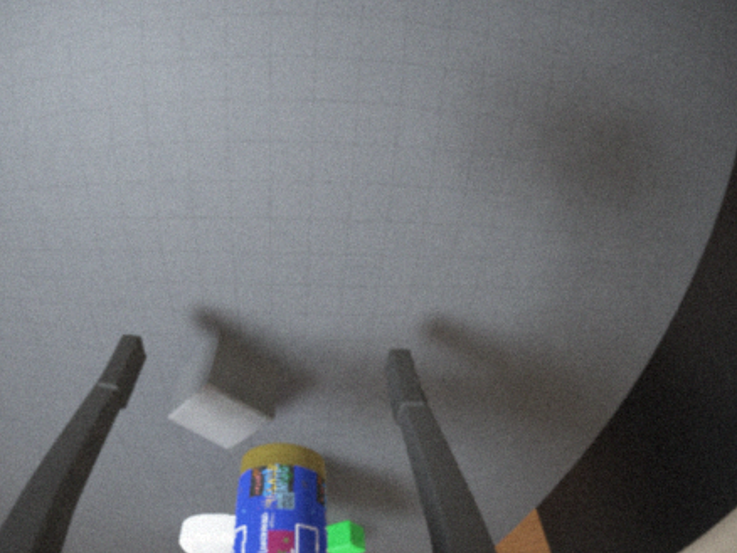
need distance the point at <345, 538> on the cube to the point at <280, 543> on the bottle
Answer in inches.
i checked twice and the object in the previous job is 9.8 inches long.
5.4 inches
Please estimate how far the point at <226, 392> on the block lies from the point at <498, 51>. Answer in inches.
6.3 inches
